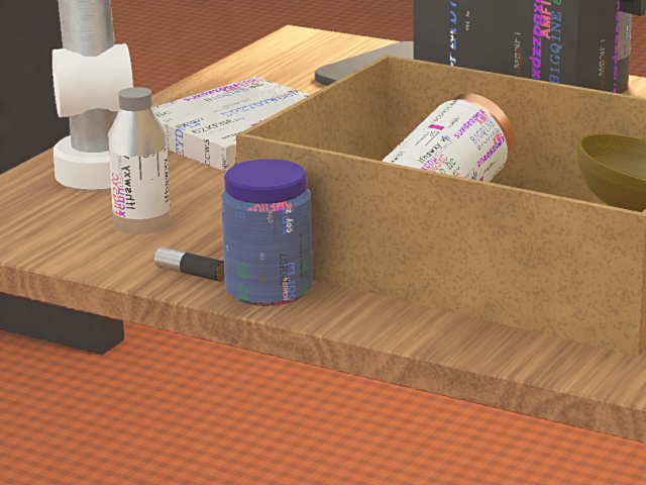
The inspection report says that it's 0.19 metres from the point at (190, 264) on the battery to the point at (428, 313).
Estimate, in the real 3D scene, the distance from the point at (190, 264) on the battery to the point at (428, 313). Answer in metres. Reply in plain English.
That's given as 0.19 metres.
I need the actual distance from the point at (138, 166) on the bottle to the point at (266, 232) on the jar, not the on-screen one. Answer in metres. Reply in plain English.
It comes to 0.18 metres.
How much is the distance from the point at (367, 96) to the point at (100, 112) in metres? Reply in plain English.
0.22 metres
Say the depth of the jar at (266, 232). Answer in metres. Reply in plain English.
The camera is 1.43 metres from the jar at (266, 232).
